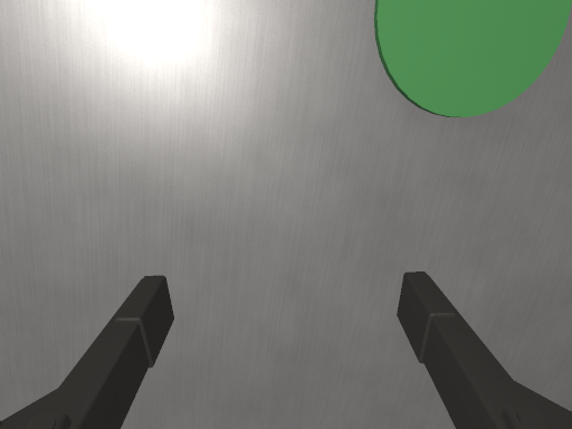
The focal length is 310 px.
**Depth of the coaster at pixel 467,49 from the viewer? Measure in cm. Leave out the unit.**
14.9

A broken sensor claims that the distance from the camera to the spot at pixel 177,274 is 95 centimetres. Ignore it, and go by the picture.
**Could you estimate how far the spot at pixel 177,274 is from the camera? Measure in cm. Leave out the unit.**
17.2

